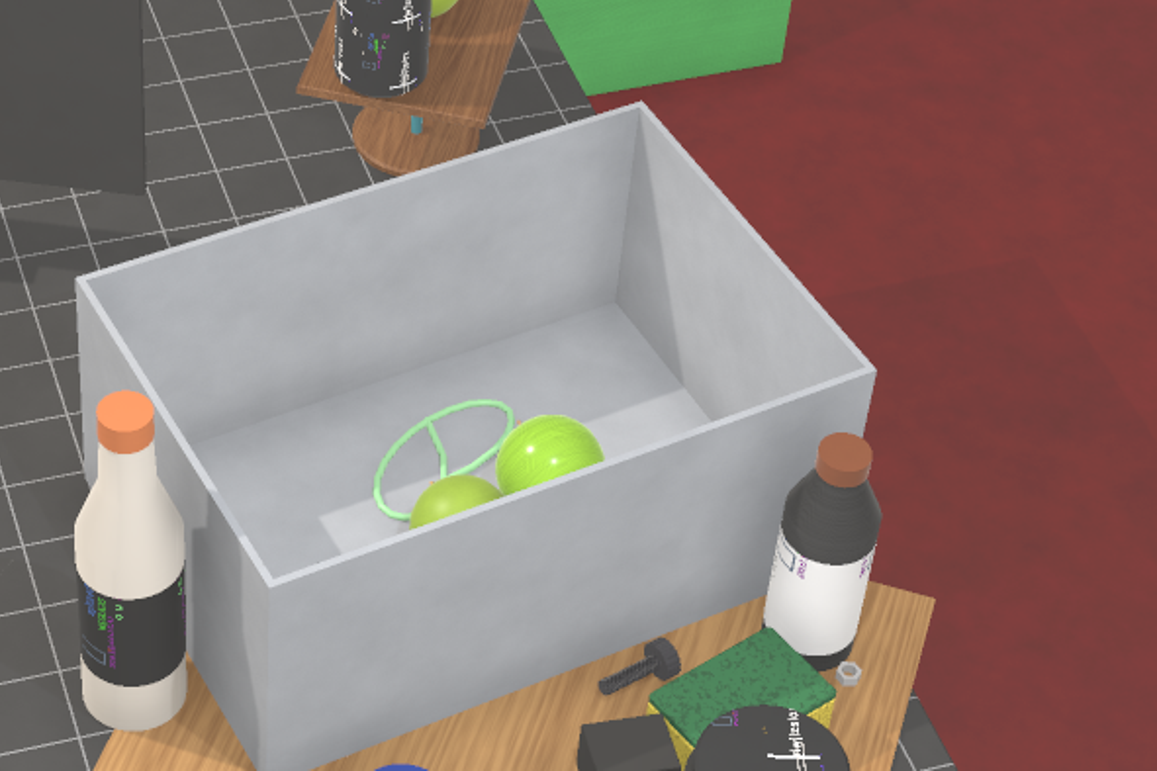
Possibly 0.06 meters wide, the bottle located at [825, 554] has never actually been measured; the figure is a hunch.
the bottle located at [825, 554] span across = 0.05 meters
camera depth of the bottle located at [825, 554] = 1.67 meters
